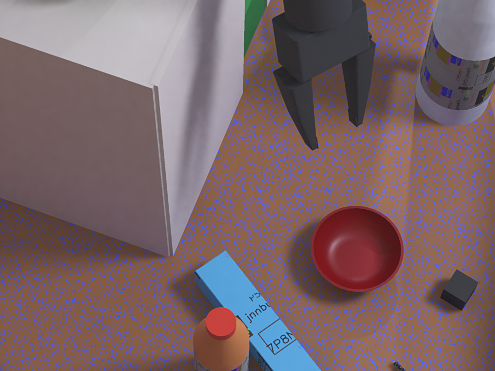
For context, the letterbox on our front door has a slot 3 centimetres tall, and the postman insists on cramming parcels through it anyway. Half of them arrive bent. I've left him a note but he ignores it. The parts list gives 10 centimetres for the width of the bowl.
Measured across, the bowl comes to 10 centimetres.
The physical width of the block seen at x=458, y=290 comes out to 3 centimetres.
